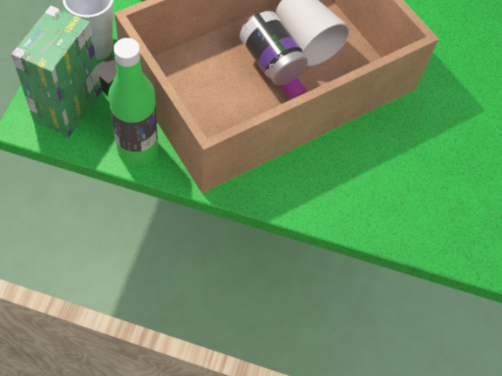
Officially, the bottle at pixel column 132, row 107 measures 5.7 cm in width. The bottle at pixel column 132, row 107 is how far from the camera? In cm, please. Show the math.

Actual span ≈ 5.7 cm (as stated)
Edges: (110, 103), (154, 100)
Span in the image = sqrt((154 - 110)^2 + (103 - 100)^2) = 44 px
Focal length ≈ 730 px
Depth = focal length * actual span / span in the image = 730 * 5.7 / 44 = 94.6 cm
